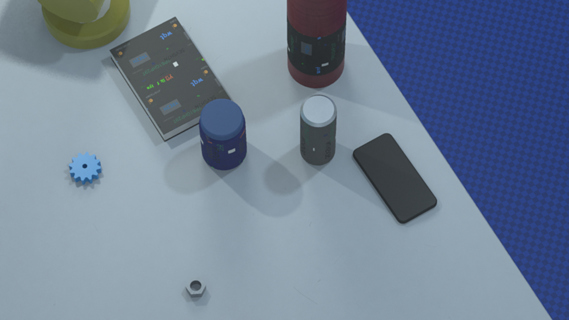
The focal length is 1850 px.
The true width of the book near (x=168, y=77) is 0.4 feet.
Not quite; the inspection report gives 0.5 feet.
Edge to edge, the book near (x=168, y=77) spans 0.5 feet.
